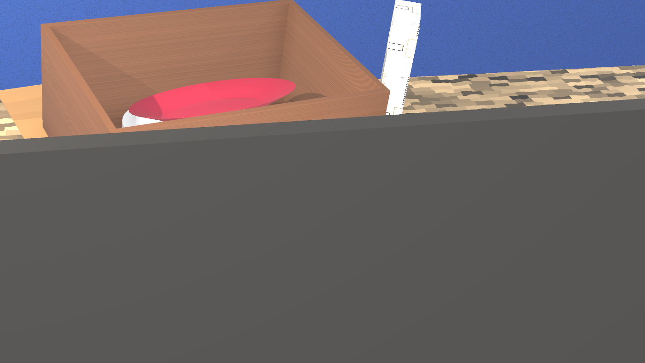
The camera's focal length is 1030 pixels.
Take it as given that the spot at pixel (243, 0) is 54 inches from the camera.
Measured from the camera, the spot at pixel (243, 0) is 54 inches away.
